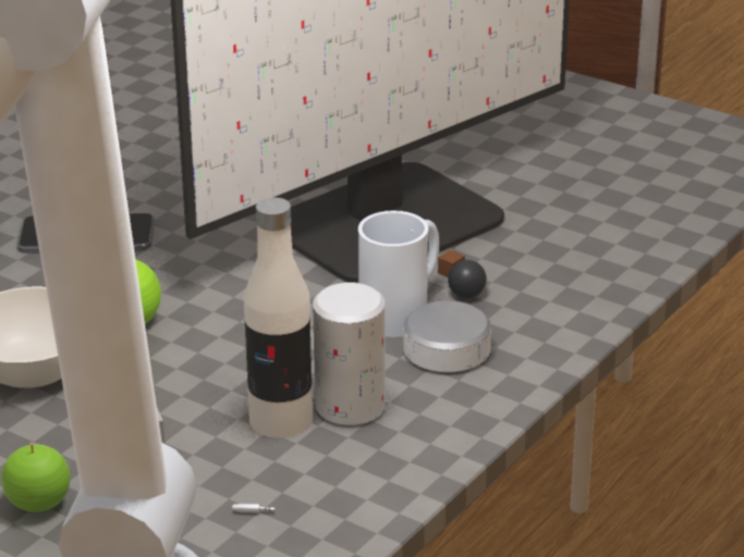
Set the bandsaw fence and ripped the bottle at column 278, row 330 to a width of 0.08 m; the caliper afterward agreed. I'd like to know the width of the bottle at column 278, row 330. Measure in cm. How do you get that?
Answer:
True span ~ 8.0 cm (your figure)
So the width is 8.0 cm.
